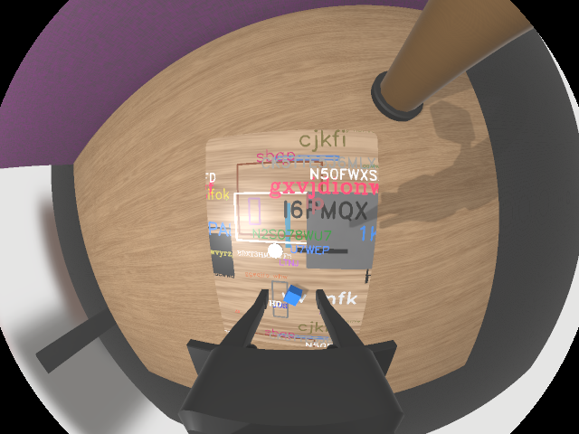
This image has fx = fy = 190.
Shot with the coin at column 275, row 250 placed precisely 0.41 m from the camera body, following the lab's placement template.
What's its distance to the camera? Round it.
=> 0.41 m
